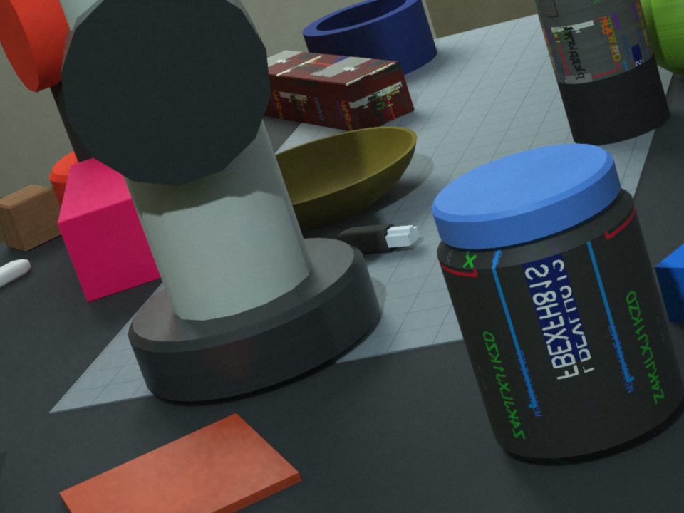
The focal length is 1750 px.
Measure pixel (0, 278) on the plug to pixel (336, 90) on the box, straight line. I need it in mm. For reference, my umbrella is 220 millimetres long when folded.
Just about 275 millimetres.
